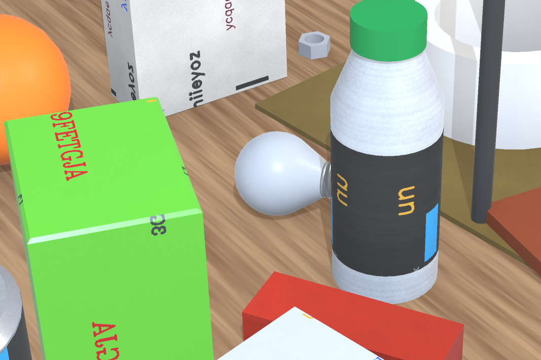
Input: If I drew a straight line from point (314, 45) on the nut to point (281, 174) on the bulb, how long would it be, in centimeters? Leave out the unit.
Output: 16.1
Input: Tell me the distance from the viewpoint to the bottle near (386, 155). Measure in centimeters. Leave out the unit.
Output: 53.1
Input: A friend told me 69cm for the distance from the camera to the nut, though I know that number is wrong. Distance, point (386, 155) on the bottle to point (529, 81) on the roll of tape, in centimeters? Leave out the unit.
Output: 14
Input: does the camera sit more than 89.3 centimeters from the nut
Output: No
